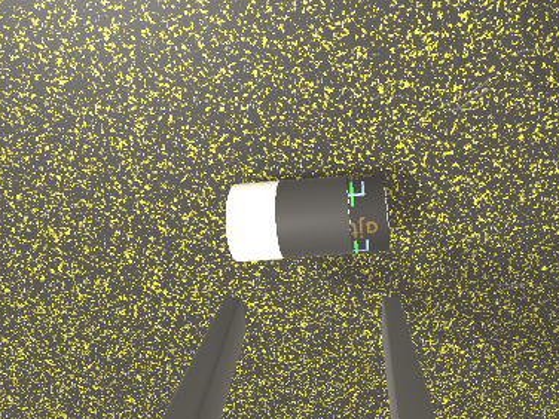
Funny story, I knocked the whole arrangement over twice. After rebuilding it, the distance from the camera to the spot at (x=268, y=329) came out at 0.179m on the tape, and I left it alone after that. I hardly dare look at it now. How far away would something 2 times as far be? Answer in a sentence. That comes to 0.358m.
